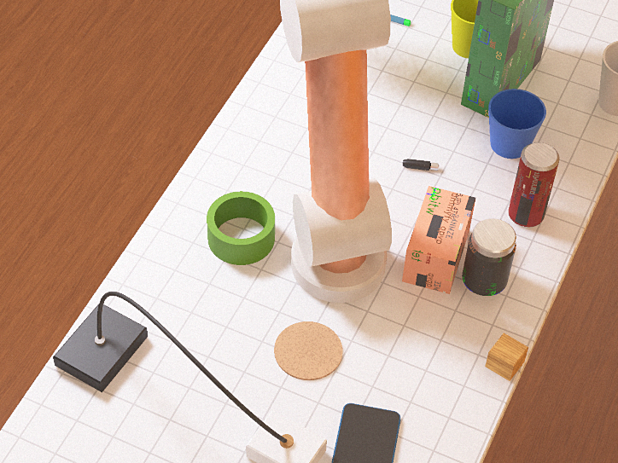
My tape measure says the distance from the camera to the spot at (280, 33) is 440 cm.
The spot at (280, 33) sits 440 cm from the camera.
